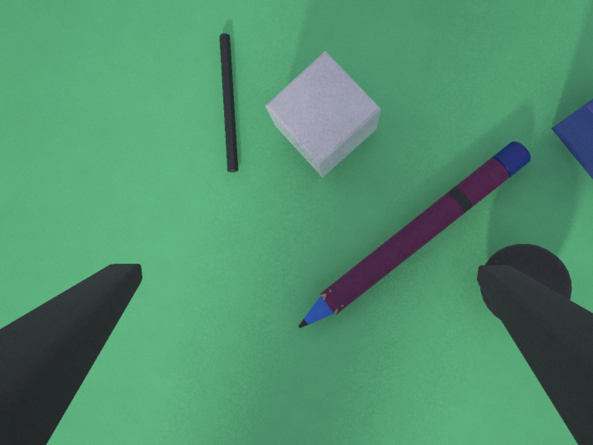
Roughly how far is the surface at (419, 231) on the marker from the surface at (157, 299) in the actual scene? 14.6 cm
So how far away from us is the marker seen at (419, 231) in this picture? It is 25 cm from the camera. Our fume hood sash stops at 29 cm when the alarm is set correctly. 25 cm
